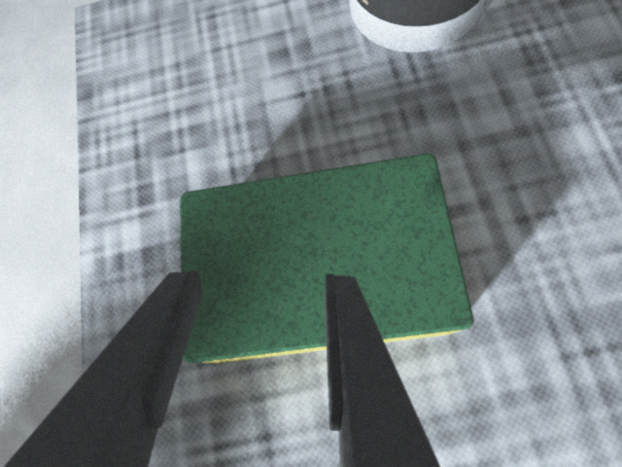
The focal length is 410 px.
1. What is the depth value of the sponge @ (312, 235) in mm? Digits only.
132
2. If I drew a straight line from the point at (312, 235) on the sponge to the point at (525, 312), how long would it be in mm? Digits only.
83
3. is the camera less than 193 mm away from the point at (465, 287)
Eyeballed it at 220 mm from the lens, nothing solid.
yes
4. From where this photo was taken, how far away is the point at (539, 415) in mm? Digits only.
137
